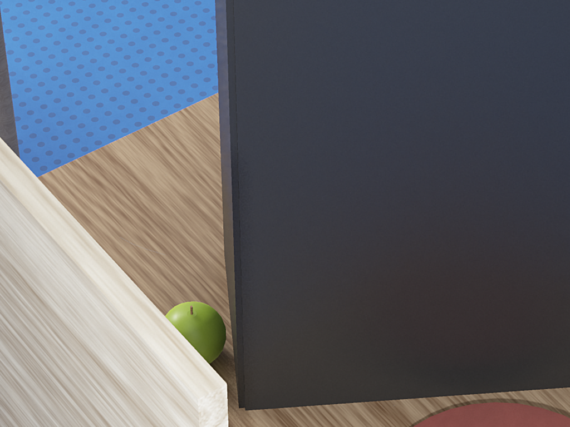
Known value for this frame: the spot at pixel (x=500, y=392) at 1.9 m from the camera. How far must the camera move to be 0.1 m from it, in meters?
That comes to 1.8 m.

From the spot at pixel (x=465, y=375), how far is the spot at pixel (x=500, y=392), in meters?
0.05 m

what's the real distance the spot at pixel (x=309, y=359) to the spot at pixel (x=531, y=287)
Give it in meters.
Straight line: 0.21 m.

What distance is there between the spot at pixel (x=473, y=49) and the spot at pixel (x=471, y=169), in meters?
Straight line: 0.13 m.

